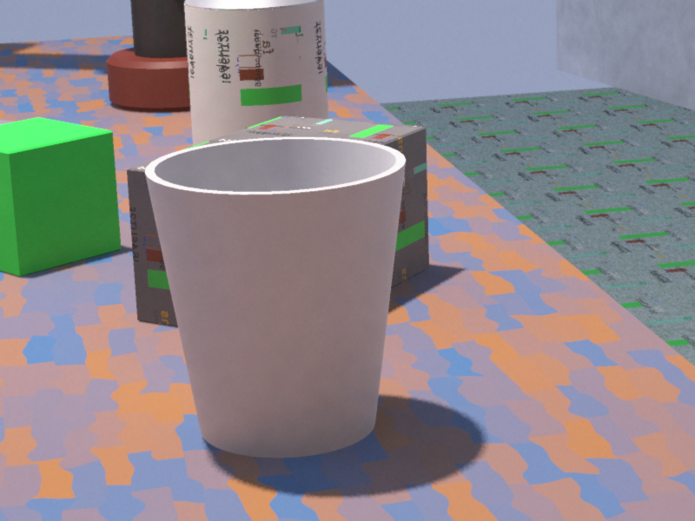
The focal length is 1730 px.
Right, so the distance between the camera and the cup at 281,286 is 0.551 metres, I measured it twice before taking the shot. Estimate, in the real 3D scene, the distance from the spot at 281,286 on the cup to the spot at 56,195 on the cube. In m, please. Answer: 0.283
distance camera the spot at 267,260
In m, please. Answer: 0.547
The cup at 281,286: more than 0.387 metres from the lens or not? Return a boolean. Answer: True
